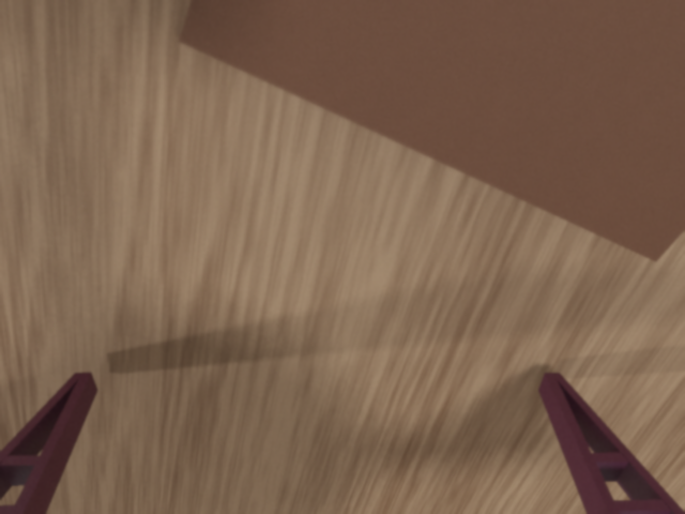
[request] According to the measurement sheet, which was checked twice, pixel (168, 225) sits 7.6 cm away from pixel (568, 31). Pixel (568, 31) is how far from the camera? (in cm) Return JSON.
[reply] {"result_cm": 7.8}
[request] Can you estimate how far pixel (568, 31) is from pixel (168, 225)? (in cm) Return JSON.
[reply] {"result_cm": 7.6}
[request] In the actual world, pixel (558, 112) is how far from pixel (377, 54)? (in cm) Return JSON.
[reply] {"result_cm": 3}
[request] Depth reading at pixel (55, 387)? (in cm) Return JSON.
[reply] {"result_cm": 12.3}
